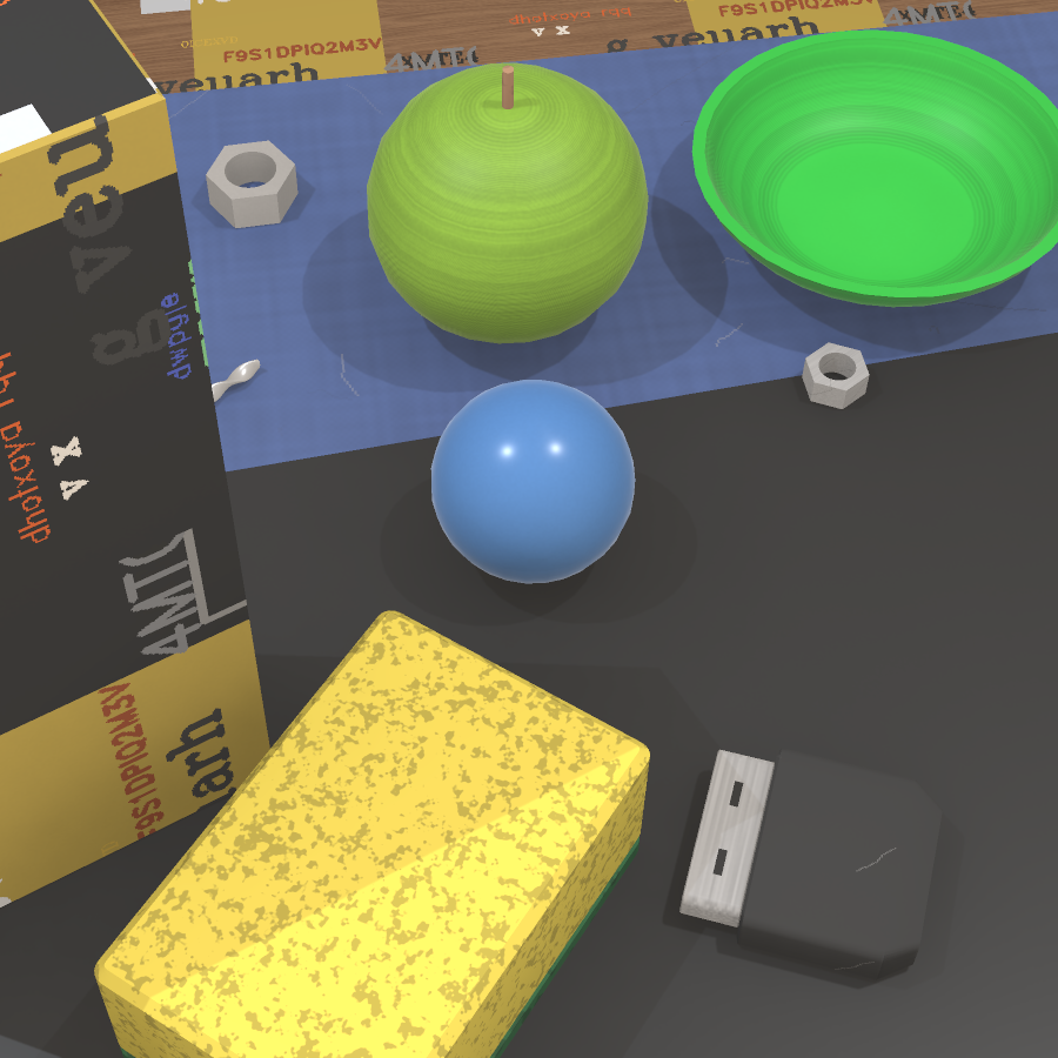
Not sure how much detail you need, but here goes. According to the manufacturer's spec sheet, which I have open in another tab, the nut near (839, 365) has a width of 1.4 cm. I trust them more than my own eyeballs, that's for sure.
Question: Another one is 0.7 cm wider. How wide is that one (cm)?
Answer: 2.1

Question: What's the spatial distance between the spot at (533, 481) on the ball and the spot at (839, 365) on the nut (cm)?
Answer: 9.8

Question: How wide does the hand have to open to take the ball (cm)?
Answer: 4

